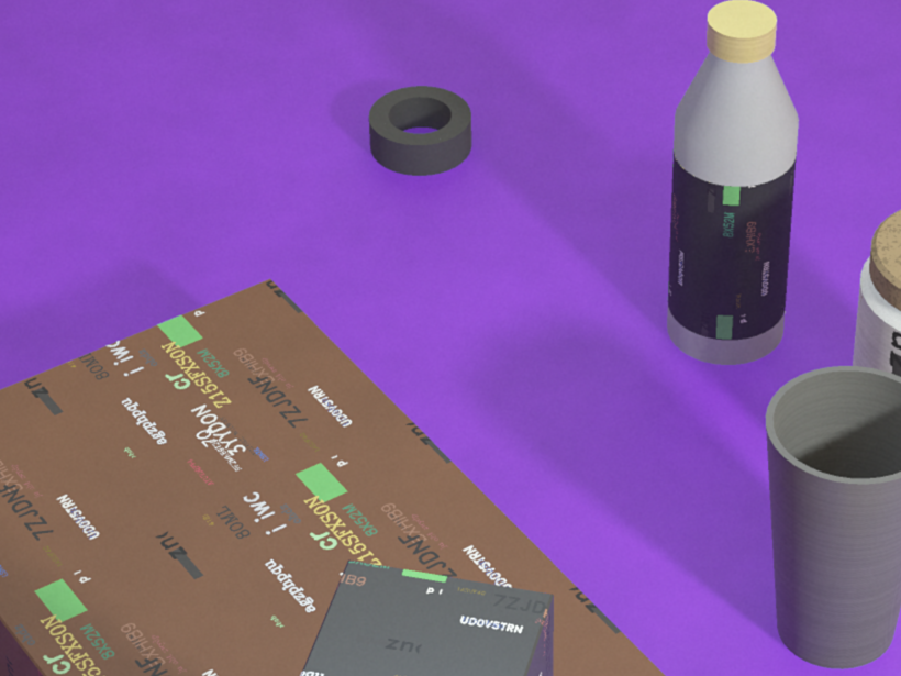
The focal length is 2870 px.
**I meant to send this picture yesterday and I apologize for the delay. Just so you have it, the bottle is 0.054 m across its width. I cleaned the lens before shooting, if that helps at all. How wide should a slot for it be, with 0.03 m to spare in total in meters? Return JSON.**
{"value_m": 0.084}

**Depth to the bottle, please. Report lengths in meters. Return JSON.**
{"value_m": 1.272}

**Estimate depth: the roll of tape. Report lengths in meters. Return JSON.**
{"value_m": 1.434}

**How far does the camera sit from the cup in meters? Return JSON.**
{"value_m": 1.121}

